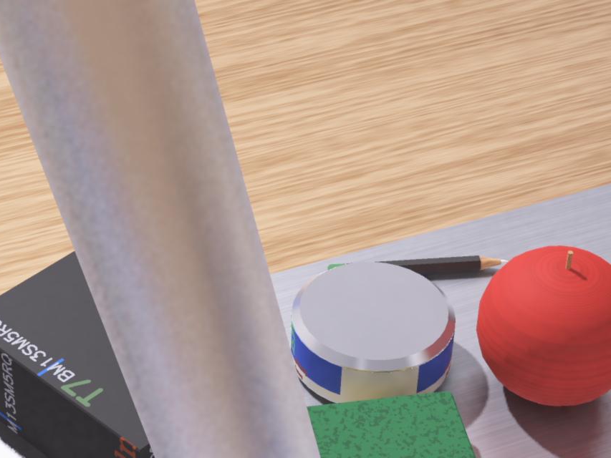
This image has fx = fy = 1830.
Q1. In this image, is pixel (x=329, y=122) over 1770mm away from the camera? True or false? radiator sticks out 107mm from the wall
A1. True

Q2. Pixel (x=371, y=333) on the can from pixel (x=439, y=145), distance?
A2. Roughly 1470mm

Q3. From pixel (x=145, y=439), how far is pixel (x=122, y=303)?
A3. Roughly 354mm

